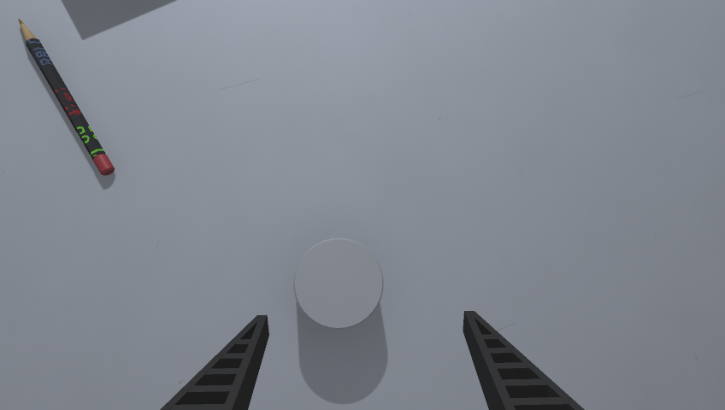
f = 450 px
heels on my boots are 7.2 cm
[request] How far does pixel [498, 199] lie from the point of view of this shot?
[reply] Depth: 31.1 cm.
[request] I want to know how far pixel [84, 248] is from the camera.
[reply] Roughly 27.7 cm from the viewpoint.
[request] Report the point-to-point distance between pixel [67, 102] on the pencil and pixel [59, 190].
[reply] Approximately 5.6 cm.
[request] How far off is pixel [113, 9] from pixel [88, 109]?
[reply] Somewhere around 7.3 cm.
